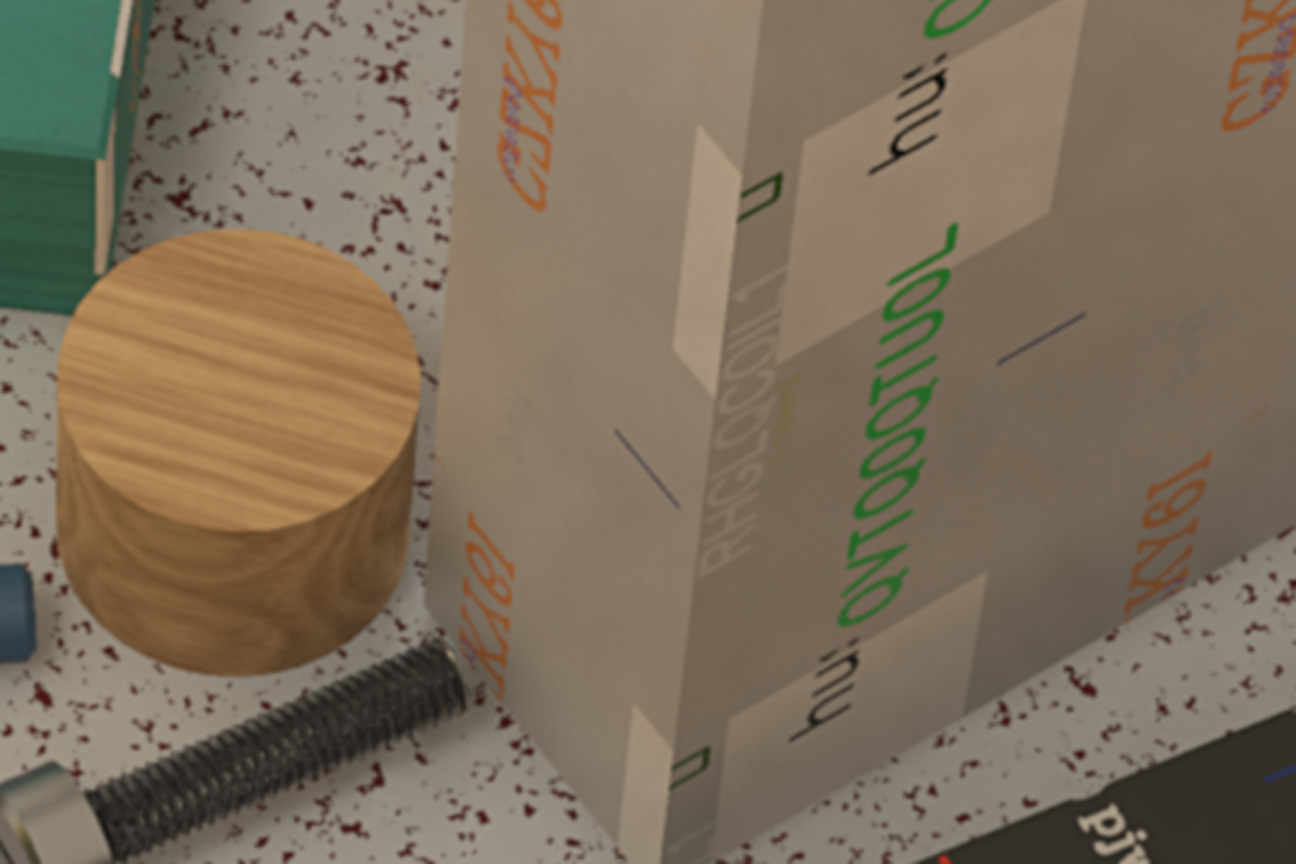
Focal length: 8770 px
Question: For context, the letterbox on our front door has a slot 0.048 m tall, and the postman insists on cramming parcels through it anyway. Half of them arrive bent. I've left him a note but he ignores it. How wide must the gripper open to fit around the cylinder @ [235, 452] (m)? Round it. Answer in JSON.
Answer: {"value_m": 0.03}

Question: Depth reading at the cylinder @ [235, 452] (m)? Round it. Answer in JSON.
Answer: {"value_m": 0.81}

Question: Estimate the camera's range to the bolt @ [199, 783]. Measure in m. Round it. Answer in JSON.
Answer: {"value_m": 0.81}

